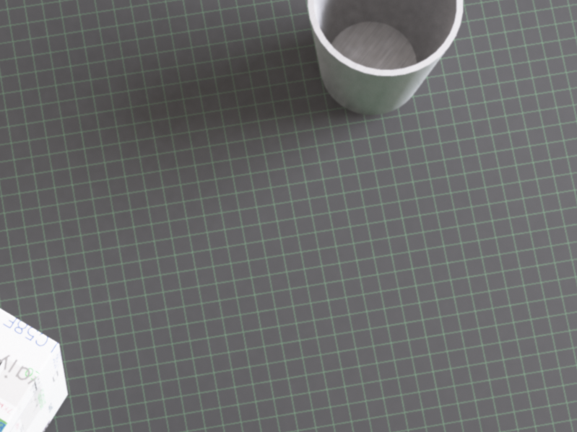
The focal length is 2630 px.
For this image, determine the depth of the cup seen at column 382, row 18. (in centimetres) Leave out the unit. 140
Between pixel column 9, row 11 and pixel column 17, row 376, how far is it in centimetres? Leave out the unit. 25
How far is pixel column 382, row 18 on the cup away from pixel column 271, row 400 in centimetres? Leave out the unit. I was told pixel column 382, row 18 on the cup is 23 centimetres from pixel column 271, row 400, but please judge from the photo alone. 21
